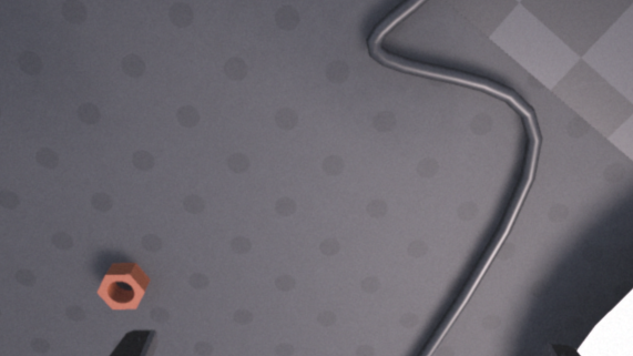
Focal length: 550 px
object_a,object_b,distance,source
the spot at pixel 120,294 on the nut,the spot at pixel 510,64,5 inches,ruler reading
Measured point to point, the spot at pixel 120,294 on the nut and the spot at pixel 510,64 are 5 inches apart.
